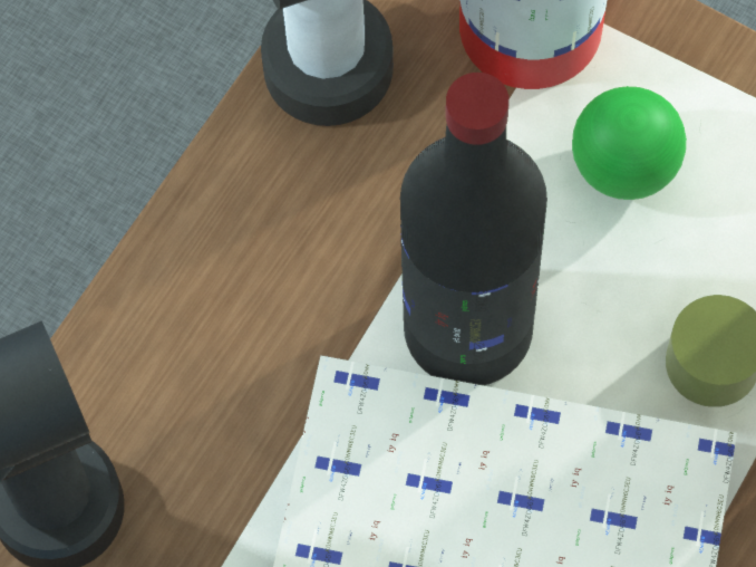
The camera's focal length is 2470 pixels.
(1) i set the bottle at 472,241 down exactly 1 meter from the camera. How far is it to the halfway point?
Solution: 0.5 meters
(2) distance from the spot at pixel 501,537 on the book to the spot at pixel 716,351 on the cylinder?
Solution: approx. 0.13 meters
